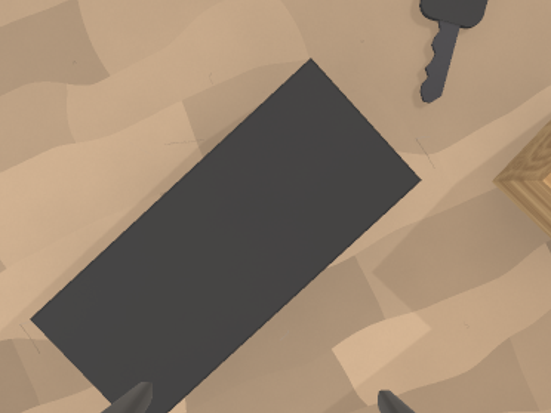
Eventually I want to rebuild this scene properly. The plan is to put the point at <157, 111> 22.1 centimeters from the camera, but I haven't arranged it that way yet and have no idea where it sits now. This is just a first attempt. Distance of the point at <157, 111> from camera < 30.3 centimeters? Yes.
